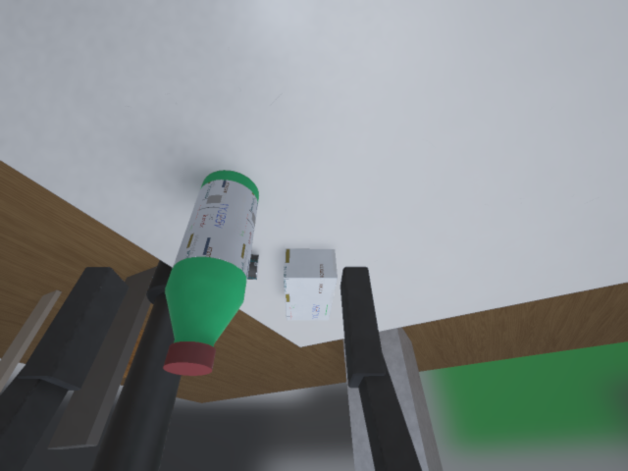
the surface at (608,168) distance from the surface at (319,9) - 319 mm
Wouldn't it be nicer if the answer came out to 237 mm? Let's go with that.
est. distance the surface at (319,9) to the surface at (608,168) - 319 mm
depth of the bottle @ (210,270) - 202 mm
